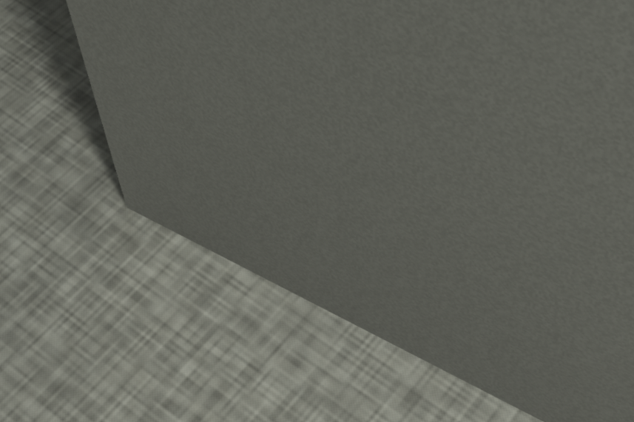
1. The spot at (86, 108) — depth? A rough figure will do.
15 inches.
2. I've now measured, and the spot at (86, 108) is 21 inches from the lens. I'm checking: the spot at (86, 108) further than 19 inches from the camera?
Yes.
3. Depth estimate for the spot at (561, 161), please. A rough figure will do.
12 inches.
